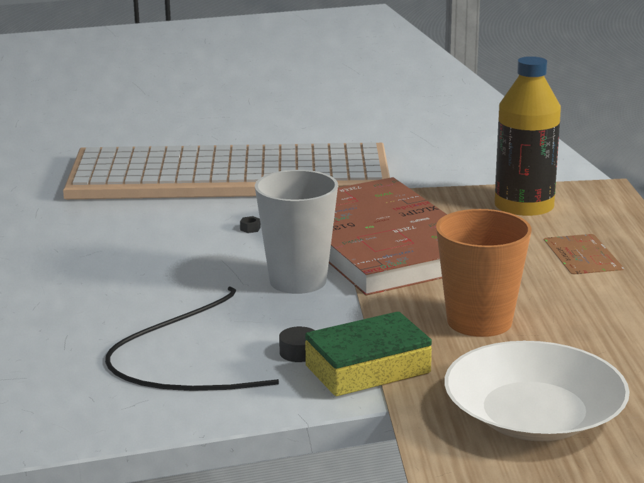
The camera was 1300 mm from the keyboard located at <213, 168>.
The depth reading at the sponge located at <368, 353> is 940 mm.
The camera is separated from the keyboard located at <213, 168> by 1300 mm.
